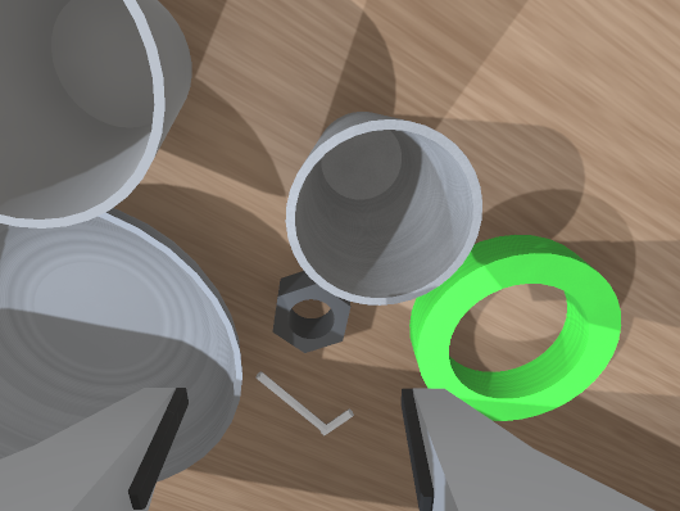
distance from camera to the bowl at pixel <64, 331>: 26.2 cm.
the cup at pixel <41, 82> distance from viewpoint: 19.6 cm.
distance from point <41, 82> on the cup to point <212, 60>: 7.2 cm.
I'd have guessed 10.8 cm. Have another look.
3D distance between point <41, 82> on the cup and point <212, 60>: 7.2 cm.
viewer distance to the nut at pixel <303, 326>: 26.1 cm.
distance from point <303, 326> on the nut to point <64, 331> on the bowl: 13.6 cm.
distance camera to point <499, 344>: 28.5 cm.
